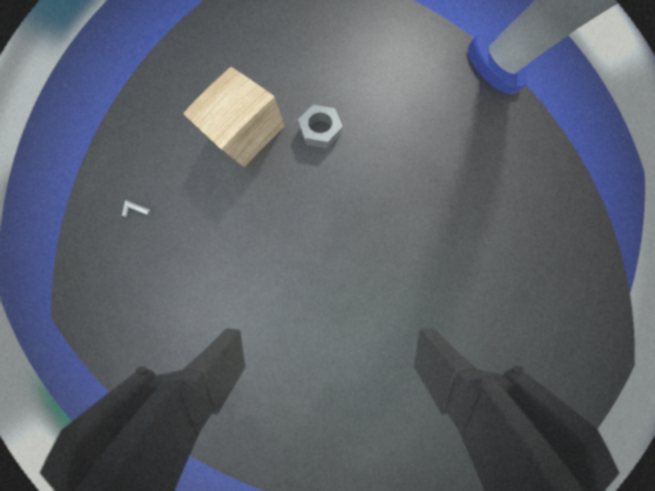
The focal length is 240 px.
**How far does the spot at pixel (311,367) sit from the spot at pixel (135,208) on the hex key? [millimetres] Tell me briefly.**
Roughly 243 millimeters.

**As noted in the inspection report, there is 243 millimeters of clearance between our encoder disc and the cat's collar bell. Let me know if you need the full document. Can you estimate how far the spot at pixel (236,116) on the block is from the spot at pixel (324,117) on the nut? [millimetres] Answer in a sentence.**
My estimate is 77 millimeters.

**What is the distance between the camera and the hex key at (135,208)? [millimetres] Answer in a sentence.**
The camera is 186 millimeters from the hex key at (135,208).

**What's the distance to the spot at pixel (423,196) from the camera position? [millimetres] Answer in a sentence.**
It's 198 millimeters away.

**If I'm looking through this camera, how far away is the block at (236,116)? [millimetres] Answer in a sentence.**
I'd estimate 139 millimeters.

